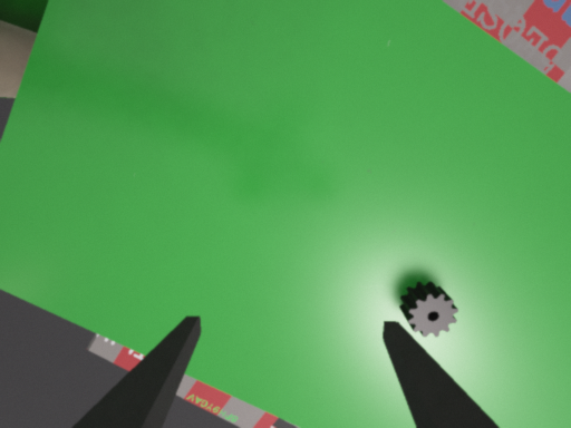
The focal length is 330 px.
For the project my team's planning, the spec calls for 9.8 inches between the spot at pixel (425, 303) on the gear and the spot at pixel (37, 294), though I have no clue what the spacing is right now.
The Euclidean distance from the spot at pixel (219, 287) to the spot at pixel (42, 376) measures 45.2 inches.
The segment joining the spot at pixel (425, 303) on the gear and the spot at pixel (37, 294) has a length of 9.4 inches.
